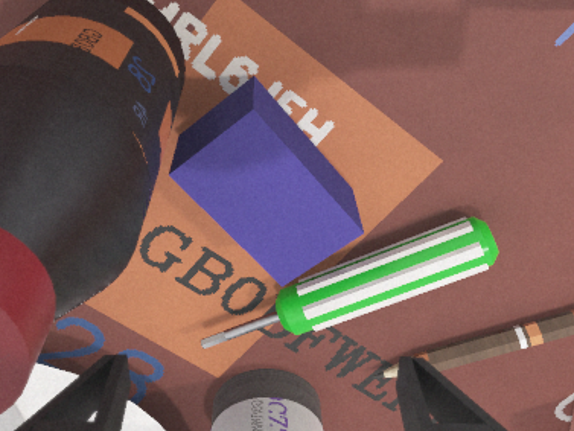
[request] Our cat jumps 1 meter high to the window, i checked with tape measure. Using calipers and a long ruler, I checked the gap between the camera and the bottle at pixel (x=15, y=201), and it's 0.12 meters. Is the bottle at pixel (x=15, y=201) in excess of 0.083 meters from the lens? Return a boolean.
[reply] True
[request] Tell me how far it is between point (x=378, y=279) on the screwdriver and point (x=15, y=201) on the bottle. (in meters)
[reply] 0.177 meters.
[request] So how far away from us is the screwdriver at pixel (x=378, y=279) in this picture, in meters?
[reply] 0.27 meters.
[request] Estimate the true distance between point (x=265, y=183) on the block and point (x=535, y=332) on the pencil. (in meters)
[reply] 0.158 meters.
